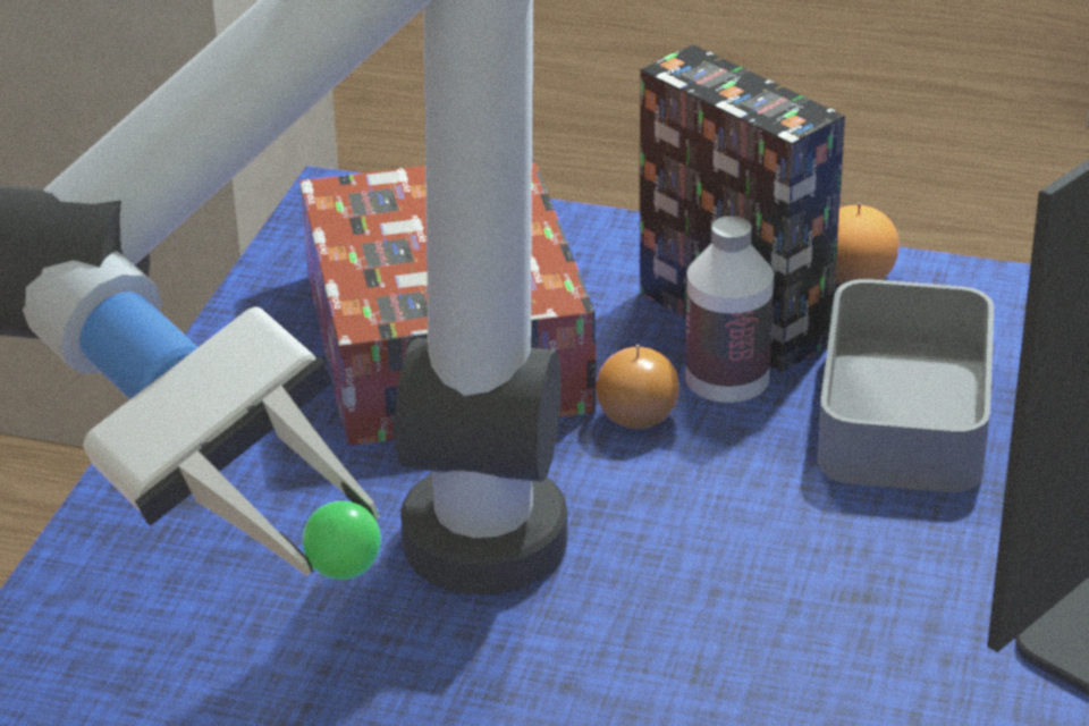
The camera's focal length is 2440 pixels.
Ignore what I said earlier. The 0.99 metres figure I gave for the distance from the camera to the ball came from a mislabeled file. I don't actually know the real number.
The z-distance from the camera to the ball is 1.32 metres.
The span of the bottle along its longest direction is 0.15 metres.
